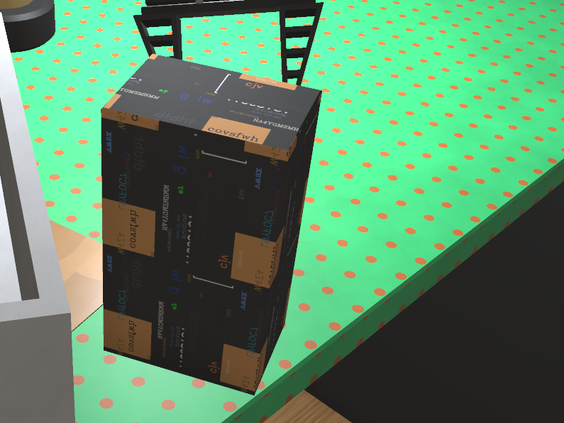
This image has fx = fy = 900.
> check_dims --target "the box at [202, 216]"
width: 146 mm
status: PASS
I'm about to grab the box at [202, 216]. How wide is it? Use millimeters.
146

